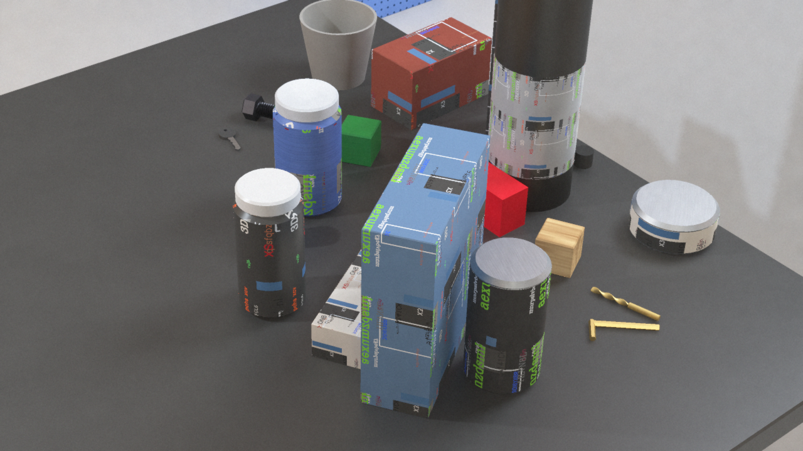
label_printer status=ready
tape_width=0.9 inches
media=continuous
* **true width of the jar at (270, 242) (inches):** 2.3
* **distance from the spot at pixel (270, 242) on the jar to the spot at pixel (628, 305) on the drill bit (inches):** 13.1
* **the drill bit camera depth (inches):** 48.3
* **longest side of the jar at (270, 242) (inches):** 5.3
